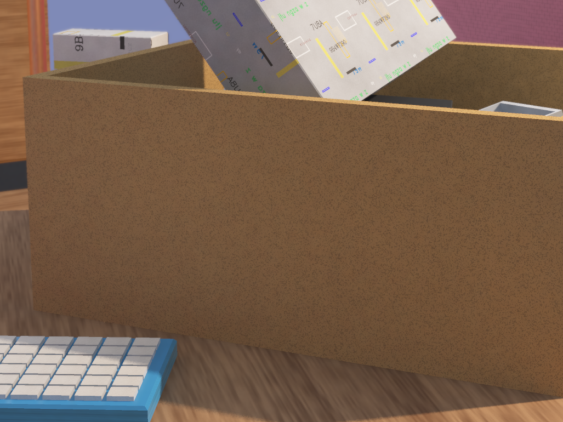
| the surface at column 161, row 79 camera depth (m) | 1.271 |
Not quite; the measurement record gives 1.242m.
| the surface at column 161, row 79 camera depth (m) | 1.242 |
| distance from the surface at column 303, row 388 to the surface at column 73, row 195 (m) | 0.232 |
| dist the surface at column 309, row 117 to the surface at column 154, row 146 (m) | 0.119 |
